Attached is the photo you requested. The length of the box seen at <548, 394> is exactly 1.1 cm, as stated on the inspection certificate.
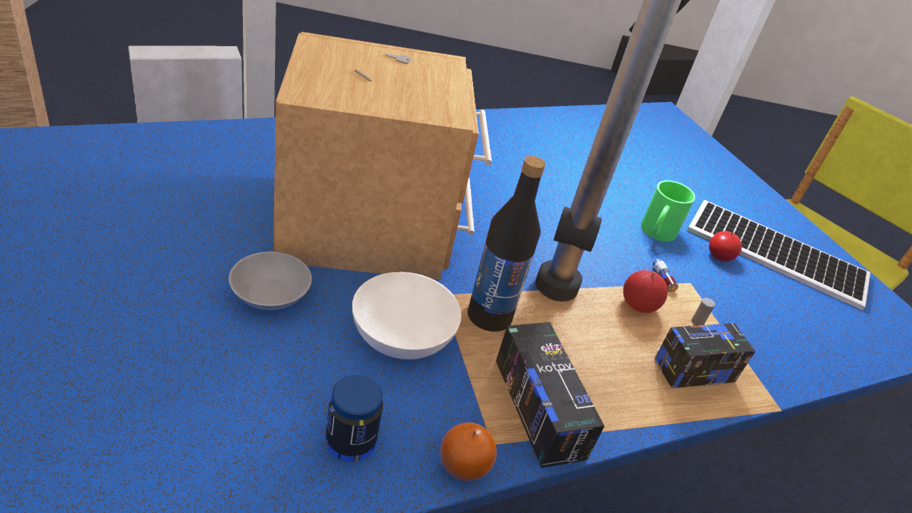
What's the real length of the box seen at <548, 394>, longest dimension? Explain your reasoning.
1.1 cm can't be right, so I'll go by the picture.
Depth ≈ 99.5 cm
Opposite edges: (521, 325), (578, 461)
Apparent span = sqrt((578 - 521)^2 + (461 - 325)^2) = 147 px
Focal length ≈ 700 px
Real span = depth * apparent span / focal length = 99.5 * 147 / 700 = 20.9 cm
